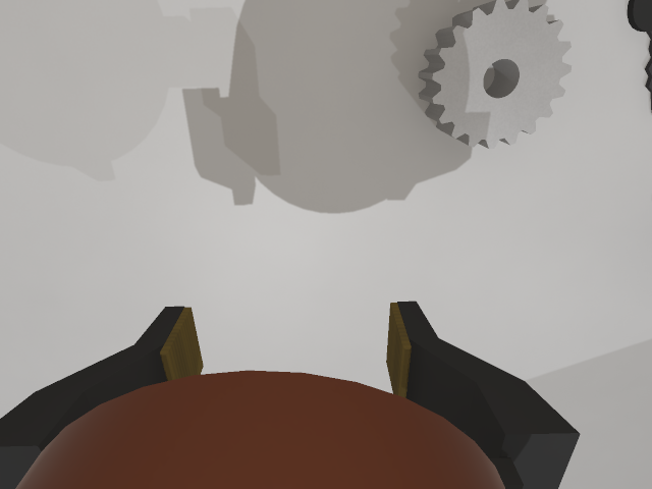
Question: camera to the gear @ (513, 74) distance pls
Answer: 13.6 cm

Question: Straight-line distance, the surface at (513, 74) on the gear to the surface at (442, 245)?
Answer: 7.7 cm

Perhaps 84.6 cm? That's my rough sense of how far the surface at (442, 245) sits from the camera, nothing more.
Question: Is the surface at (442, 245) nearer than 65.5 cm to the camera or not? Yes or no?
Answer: Yes

